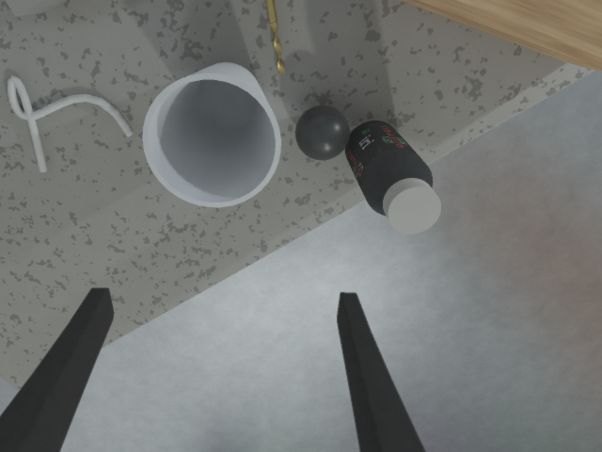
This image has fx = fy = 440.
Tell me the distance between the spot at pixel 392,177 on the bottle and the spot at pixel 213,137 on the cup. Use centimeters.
13.4
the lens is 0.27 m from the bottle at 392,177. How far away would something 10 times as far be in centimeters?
270
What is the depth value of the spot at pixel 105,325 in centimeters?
11.4
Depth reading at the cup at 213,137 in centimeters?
32.1
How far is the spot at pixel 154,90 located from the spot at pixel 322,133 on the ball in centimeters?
12.9
